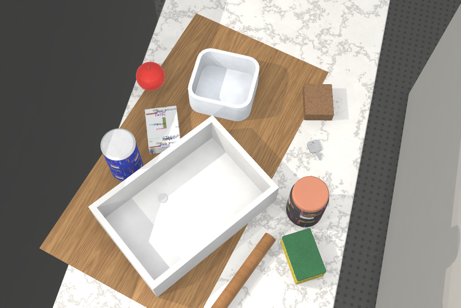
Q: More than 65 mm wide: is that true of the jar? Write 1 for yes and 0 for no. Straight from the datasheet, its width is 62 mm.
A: 0
